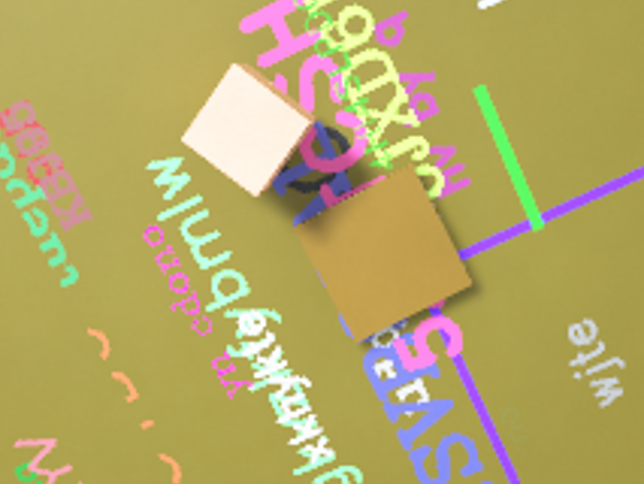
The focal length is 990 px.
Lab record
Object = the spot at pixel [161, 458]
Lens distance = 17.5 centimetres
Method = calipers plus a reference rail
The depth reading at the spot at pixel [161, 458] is 17.5 centimetres.
